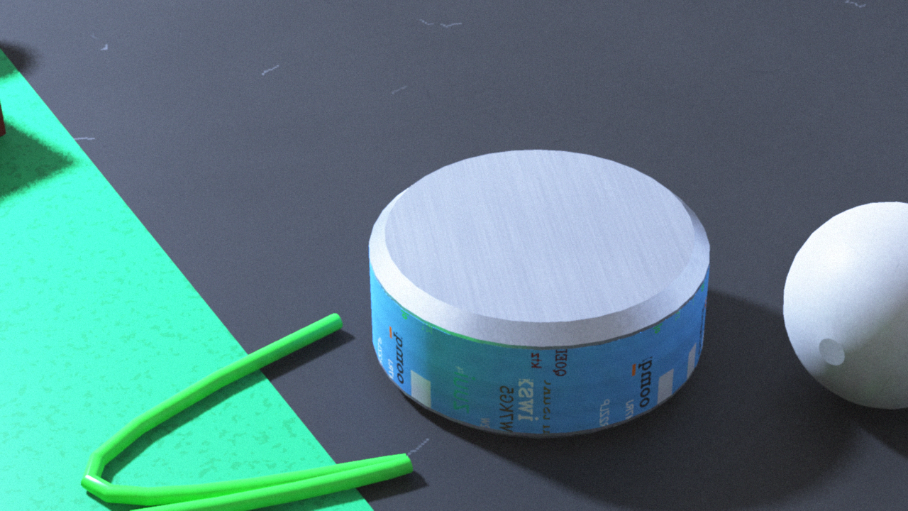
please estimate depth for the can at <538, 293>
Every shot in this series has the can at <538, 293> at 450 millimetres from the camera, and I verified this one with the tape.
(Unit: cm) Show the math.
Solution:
Depth ≈ 45.0 cm (as stated)
So the depth is 45.0 cm.
